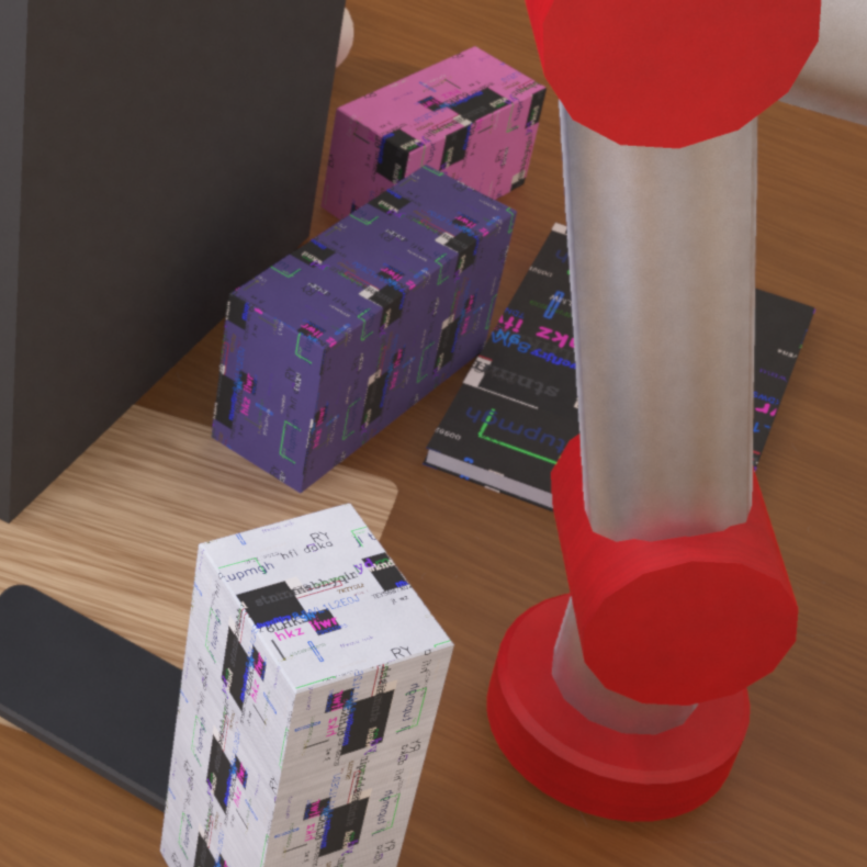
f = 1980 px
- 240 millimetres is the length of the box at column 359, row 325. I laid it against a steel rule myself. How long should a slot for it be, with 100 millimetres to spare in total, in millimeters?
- It works out to 340 millimetres.
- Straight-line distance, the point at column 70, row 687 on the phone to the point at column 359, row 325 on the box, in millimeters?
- It comes to 277 millimetres.
